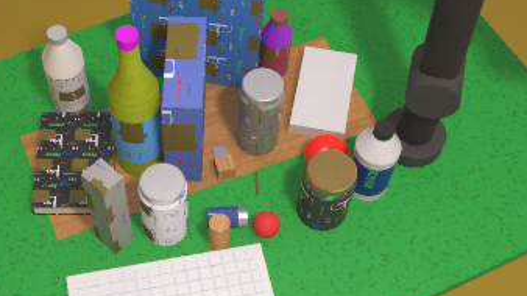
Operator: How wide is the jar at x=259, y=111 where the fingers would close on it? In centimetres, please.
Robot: ~6.4 centimetres
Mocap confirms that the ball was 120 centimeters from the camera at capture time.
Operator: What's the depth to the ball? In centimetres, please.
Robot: 120 centimetres
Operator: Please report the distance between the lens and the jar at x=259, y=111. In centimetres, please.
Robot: ~119.1 centimetres
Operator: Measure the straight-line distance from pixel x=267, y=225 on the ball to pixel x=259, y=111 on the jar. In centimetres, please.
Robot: ~16.8 centimetres
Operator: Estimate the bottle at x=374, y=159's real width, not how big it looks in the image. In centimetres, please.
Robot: ~6.2 centimetres
